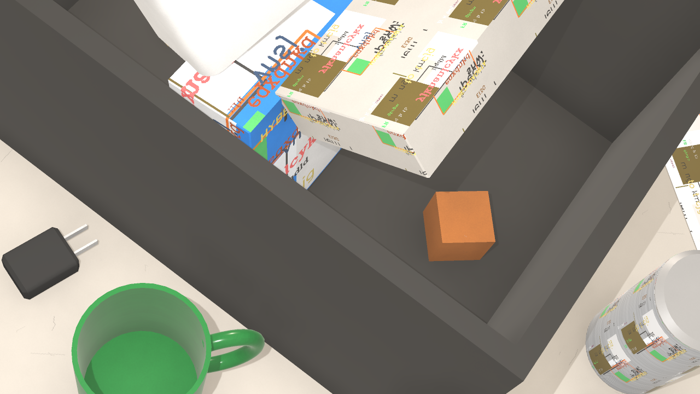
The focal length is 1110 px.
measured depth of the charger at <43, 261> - 0.718 m
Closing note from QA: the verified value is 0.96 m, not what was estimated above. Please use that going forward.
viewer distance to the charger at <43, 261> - 0.96 m
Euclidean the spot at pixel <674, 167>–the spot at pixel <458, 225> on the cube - 1.331 m
